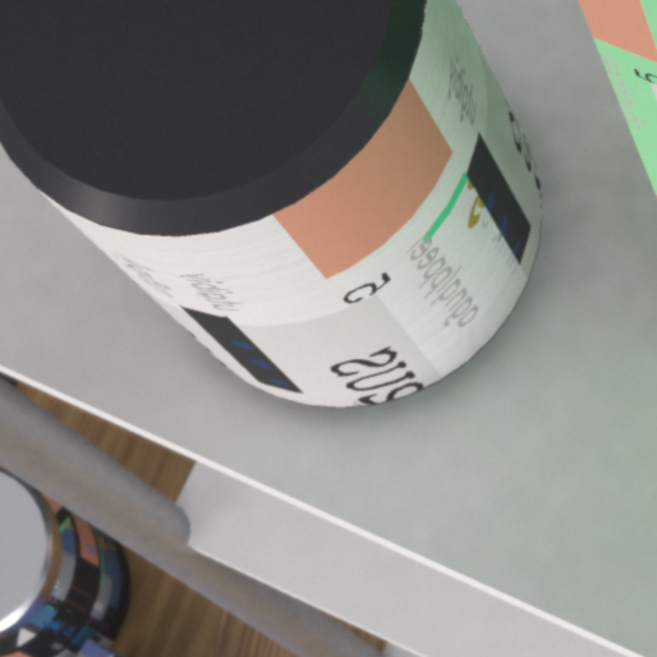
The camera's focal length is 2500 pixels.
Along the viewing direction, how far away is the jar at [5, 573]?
0.989 m
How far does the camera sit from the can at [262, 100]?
0.376 m
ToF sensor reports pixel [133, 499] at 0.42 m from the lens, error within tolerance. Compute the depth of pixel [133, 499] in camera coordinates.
0.42 m
